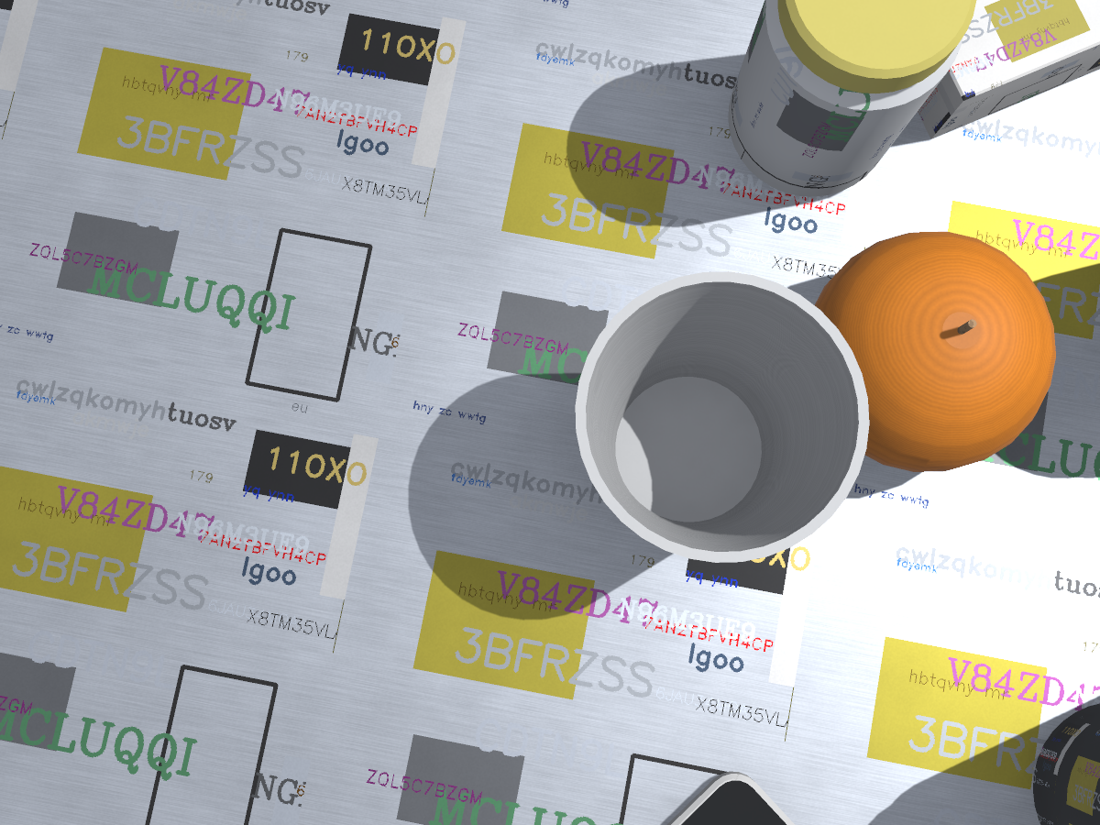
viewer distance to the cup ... 45 centimetres
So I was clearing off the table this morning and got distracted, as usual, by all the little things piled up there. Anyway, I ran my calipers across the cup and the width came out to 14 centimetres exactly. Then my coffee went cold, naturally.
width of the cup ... 14 centimetres
